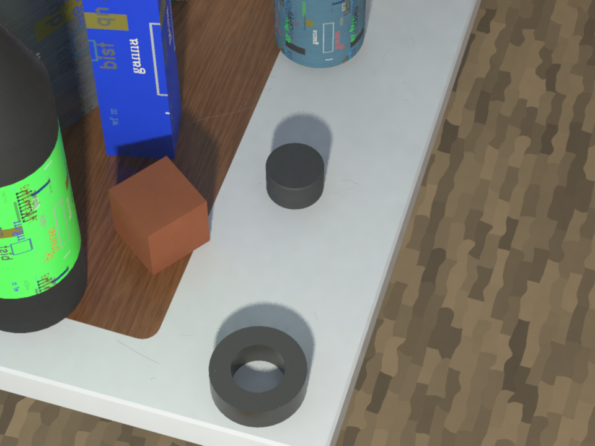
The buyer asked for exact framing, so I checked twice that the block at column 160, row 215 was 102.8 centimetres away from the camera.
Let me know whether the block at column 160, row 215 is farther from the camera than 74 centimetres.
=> Yes.
